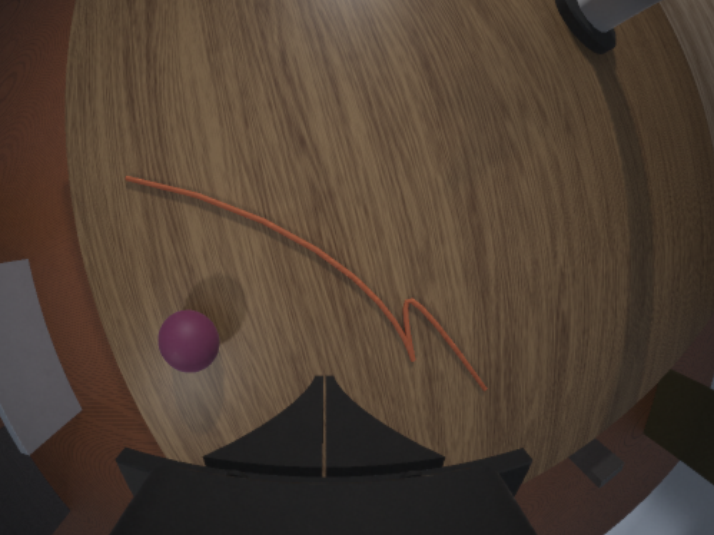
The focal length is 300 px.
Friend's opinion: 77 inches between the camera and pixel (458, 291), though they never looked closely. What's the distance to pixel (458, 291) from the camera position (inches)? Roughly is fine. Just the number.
9
